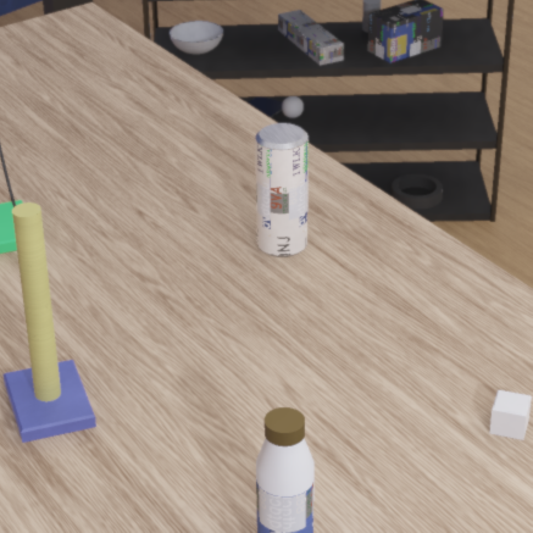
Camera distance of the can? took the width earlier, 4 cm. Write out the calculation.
Physical span = 4.0 cm (from the question)
Endpoints: (256, 190), (306, 190)
Apparent span = 306 − 256 = 50 px
Focal length ≈ 1420 px
Depth = focal length × physical span / apparent span = 1420 × 4.0 / 50 = 113.6 cm
